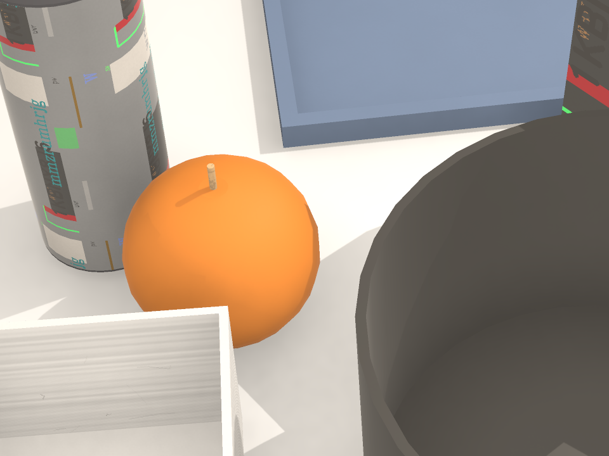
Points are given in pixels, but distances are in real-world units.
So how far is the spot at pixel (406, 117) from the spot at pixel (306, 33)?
7.7 centimetres.
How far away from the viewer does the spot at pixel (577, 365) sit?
46.2 centimetres.
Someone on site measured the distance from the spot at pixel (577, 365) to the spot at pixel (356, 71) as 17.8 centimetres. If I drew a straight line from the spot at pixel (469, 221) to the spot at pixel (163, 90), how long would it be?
19.6 centimetres.
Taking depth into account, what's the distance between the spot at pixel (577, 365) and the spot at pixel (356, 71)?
17.8 centimetres.
